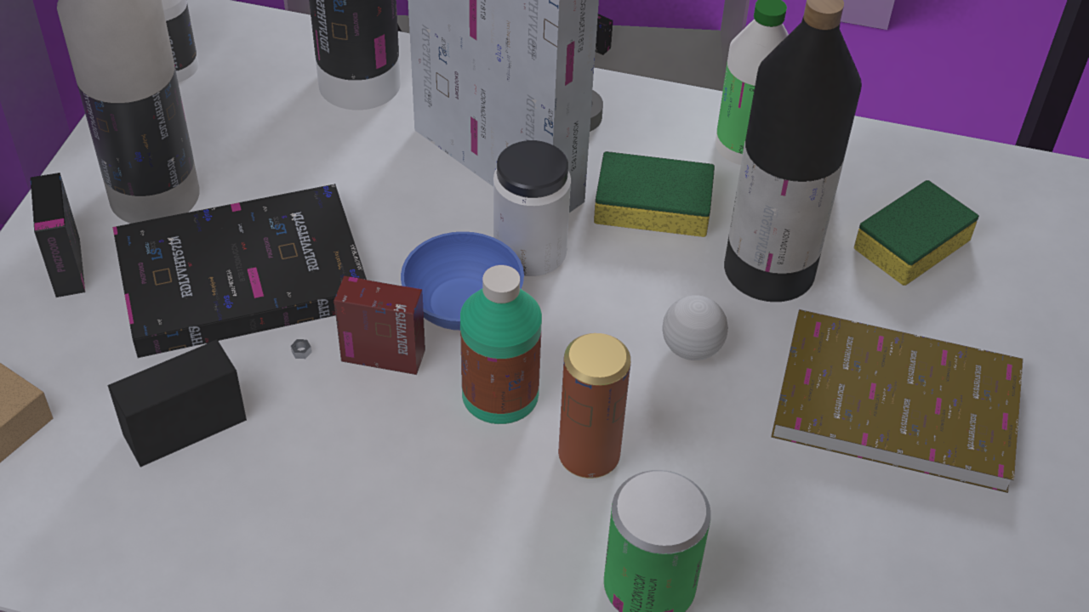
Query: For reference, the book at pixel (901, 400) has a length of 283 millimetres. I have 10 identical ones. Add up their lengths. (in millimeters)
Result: 2830
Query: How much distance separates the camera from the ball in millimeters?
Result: 1784
